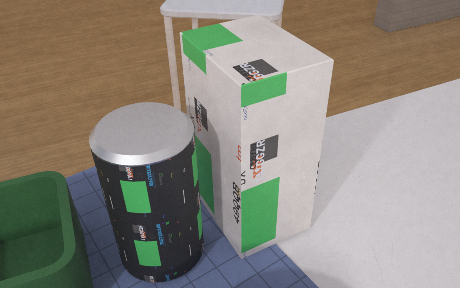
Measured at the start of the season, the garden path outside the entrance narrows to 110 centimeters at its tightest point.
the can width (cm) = 6.3
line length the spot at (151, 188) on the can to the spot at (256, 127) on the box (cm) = 7.4
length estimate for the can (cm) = 13.1
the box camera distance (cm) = 26.4
